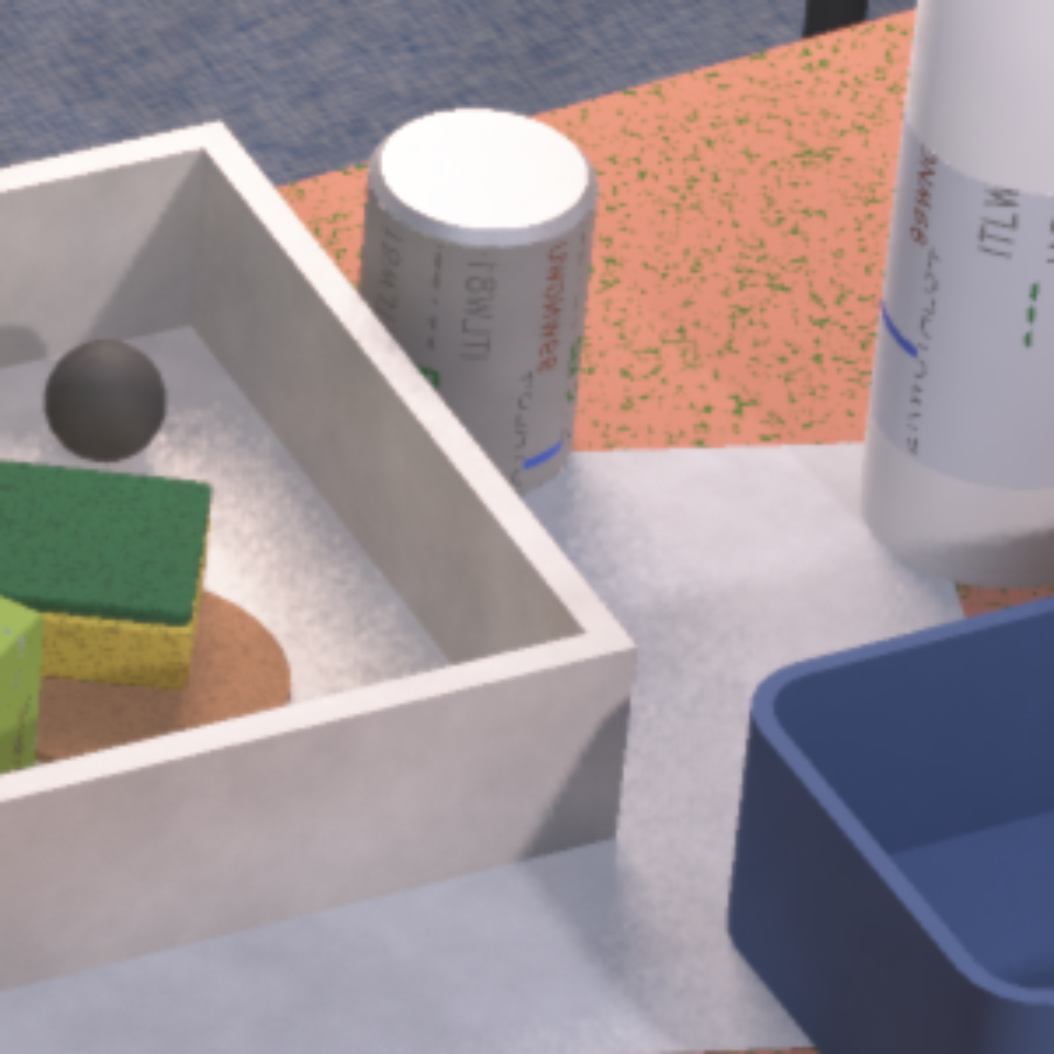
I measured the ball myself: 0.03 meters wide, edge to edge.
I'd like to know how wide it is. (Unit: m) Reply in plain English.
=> The ball has a width of 0.03 meters.
